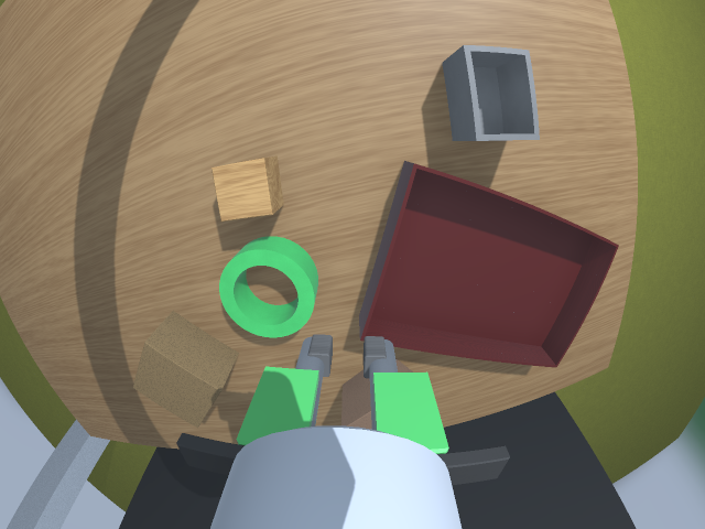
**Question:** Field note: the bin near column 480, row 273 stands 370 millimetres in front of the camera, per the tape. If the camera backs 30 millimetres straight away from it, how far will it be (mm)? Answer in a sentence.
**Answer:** It works out to 400 millimetres.

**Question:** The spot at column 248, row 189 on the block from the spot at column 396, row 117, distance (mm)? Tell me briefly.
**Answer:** Straight line: 172 millimetres.

